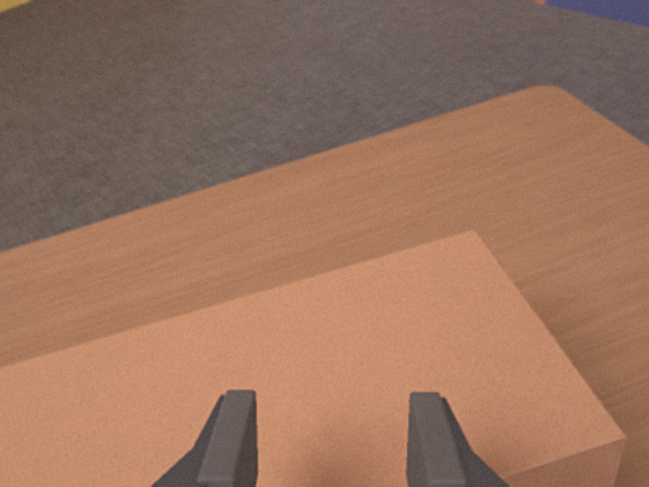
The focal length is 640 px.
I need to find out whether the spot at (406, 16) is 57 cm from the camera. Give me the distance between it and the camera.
Close to 59.4 cm.
